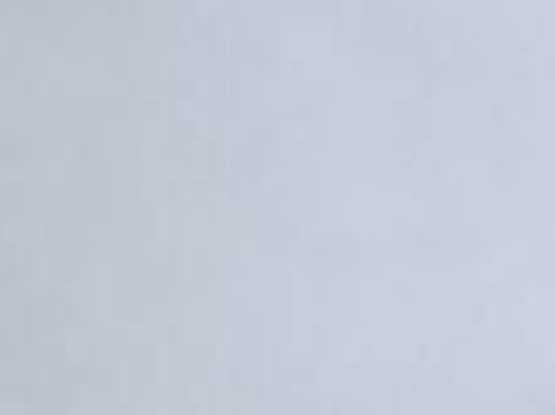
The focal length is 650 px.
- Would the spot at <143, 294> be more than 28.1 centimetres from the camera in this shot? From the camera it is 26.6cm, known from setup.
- No.
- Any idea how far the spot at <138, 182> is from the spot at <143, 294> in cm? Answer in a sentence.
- Measured in 3D, the distance from the spot at <138, 182> to the spot at <143, 294> is 4.6 centimetres.
